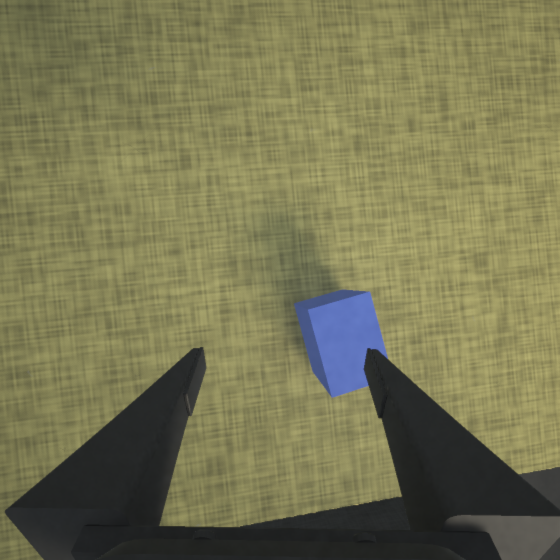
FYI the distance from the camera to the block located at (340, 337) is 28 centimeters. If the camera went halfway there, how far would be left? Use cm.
Going by the figure you gave, it's 14 centimeters.
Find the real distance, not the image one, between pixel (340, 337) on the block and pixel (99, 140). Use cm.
I get 32.8 centimeters.
